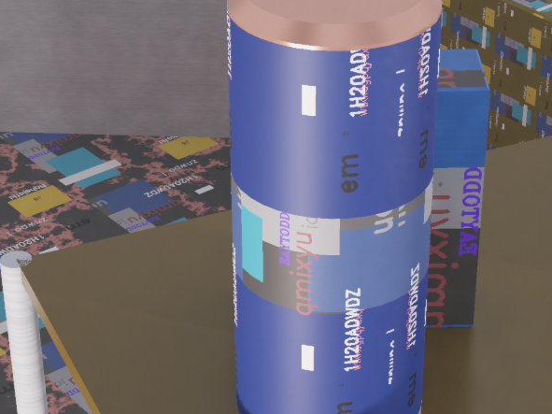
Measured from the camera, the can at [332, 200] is 387 millimetres away.
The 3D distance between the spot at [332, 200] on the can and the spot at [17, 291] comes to 176 millimetres.
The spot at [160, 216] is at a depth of 3136 millimetres.
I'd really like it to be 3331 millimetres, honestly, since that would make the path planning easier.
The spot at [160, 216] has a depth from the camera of 3136 millimetres.
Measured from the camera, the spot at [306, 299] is 404 millimetres away.
